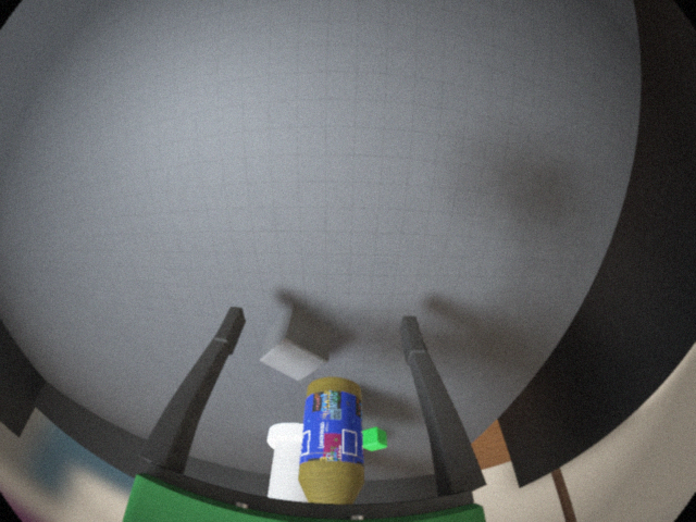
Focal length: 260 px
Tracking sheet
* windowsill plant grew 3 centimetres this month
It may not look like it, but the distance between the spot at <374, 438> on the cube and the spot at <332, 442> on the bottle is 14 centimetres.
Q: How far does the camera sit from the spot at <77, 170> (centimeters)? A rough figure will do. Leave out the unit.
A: 12
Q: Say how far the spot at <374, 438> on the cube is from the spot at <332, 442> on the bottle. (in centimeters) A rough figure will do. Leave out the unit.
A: 14
